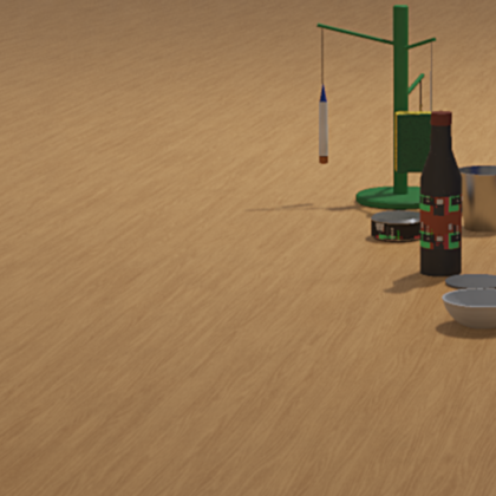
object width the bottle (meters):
0.06
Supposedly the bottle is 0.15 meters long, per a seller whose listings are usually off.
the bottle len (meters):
0.23
